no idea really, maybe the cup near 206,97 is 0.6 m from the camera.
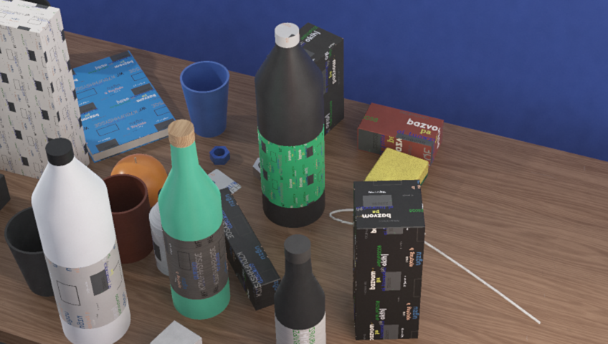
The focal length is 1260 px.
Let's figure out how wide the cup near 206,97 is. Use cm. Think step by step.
Distance ≈ 183.0 cm
Edge pixels: (185, 99), (227, 99)
Size in pixels = 227 - 185 = 42 px
True size = distance * size in pixels / focal length = 183.0 * 42 / 1260 = 6.1 cm
